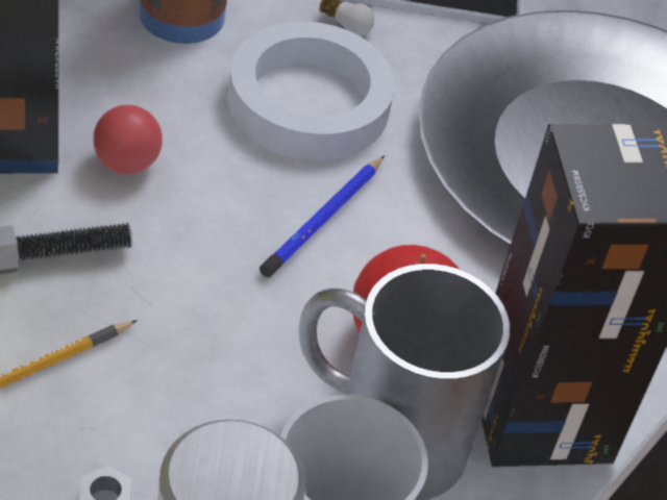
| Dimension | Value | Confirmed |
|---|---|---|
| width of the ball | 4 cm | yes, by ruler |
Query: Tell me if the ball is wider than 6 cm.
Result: nope
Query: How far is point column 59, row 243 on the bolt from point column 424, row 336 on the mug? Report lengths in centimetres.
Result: ~21 cm
